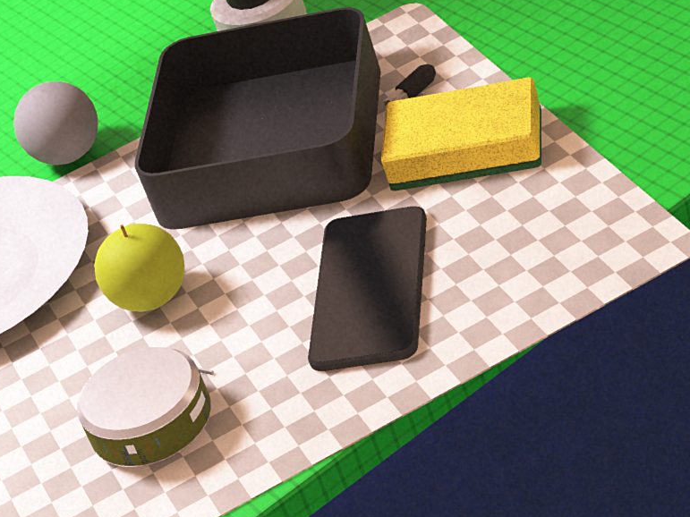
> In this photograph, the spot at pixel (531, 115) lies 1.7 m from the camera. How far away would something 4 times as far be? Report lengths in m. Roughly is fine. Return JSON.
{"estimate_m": 6.8}
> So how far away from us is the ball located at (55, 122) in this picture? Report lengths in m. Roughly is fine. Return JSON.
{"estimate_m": 1.8}
